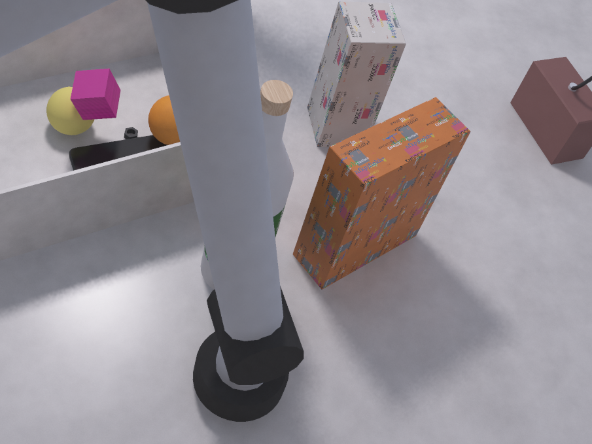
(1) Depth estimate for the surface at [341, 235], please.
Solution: Estimated at 961 millimeters.
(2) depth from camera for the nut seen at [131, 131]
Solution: Its depth is about 1125 millimeters.
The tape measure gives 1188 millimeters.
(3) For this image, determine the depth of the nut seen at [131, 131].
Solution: No need to estimate: it's 1188 millimeters.
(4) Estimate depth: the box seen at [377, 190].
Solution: That's 971 millimeters.
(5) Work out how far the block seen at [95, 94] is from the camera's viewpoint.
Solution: Depth: 1081 millimeters.
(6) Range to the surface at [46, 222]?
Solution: Depth: 1025 millimeters.
